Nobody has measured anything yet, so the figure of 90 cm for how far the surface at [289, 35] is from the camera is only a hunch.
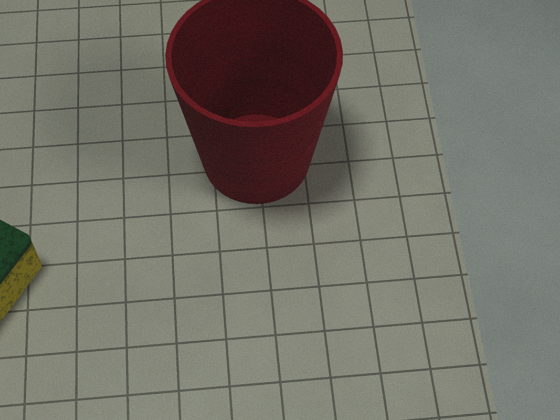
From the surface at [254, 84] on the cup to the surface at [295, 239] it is 9.2 cm.
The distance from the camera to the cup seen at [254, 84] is 57.4 cm.
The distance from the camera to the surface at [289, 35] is 53.8 cm.
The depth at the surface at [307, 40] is 53.1 cm.
